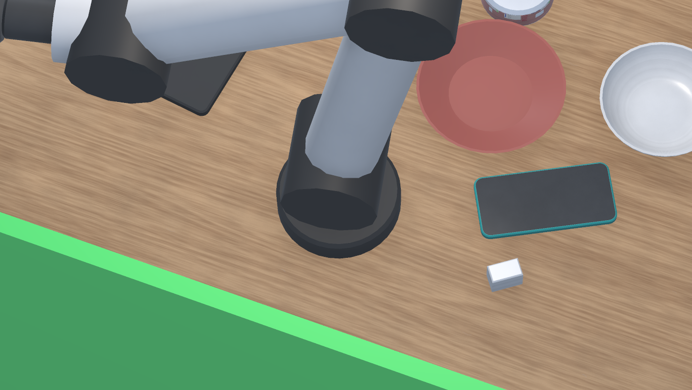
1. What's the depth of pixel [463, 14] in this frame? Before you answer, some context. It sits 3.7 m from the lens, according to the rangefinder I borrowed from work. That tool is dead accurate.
3.7 m
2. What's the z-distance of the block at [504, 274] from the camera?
3.52 m
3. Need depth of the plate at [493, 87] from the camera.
3.65 m
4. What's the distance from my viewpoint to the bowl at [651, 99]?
3.64 m
